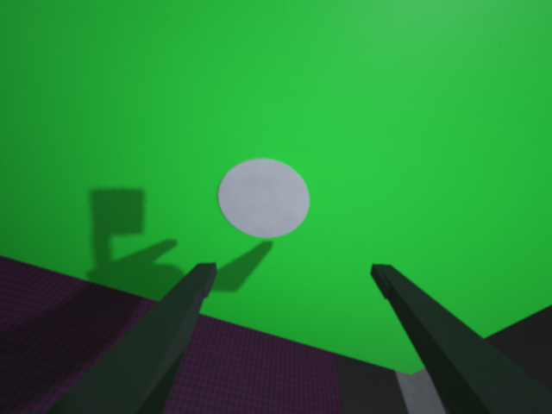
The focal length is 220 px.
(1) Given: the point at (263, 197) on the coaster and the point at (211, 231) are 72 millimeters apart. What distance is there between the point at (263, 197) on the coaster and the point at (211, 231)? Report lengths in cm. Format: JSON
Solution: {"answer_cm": 7.2}
